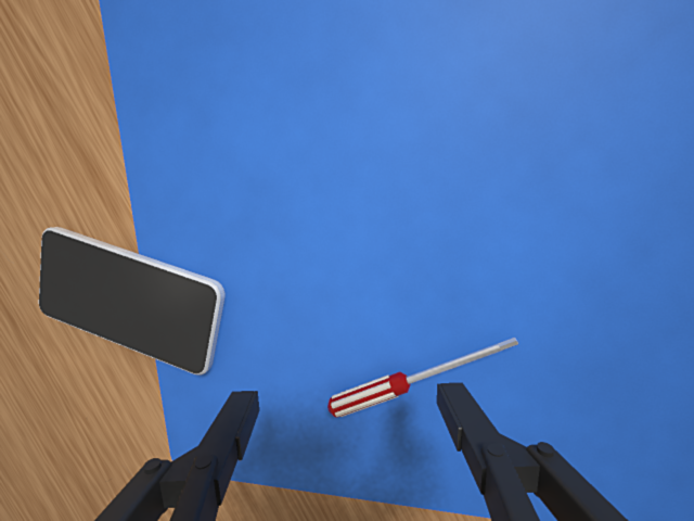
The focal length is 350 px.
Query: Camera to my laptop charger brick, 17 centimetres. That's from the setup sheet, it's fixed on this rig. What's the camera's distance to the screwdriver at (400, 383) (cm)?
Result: 21 centimetres
